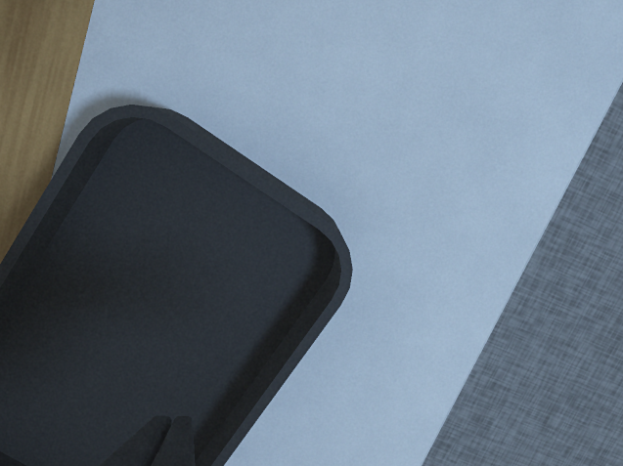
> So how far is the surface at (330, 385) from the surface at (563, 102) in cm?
Around 16.9cm, point to point.
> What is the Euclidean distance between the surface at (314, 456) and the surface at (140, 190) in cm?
They're about 15.5cm apart.
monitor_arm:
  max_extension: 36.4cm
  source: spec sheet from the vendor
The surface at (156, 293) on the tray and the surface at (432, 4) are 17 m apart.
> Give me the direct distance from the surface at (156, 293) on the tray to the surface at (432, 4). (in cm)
Roughly 17.4cm. The 17 m figure must have the wrong number or unit.
